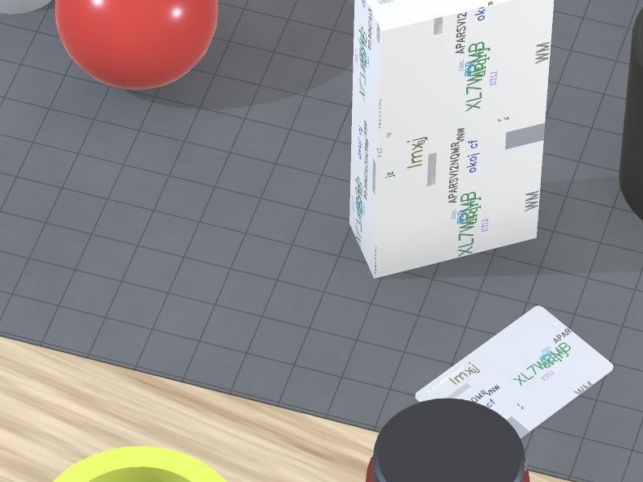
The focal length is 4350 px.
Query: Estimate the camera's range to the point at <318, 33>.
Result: I'd say 2.27 meters.
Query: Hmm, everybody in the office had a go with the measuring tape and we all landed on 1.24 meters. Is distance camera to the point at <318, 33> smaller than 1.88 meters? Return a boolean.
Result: True
